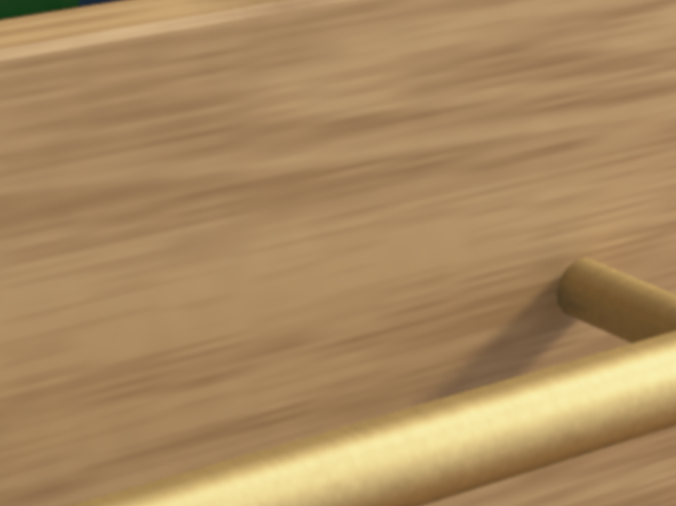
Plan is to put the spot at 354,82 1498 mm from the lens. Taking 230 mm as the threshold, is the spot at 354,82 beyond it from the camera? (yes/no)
yes
